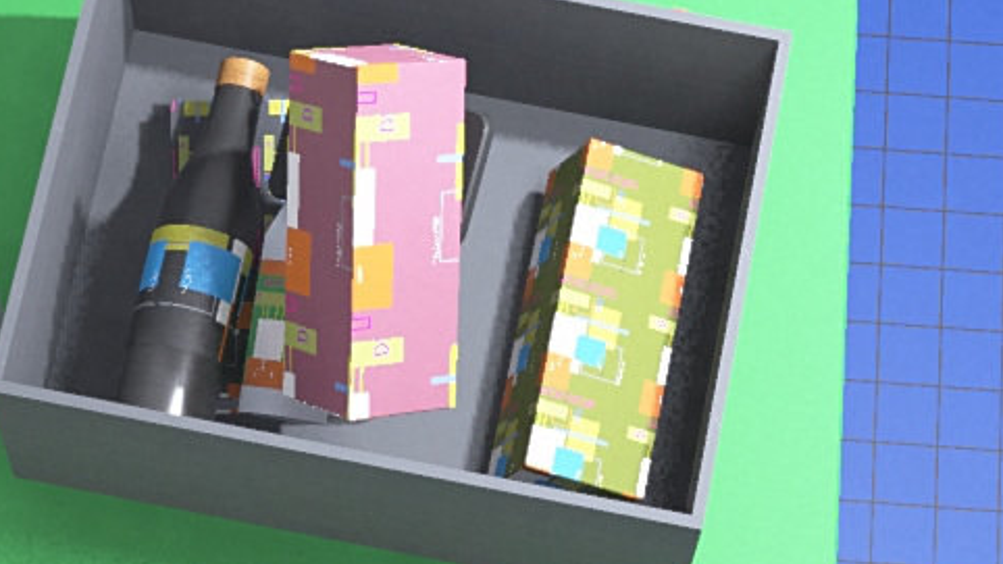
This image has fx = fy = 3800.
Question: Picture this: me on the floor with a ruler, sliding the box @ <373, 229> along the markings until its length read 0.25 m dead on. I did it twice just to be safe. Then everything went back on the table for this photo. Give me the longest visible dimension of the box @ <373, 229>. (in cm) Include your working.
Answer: Actual size ~ 25.0 cm, as given
No estimate is needed, so the answer is 25.0 cm.
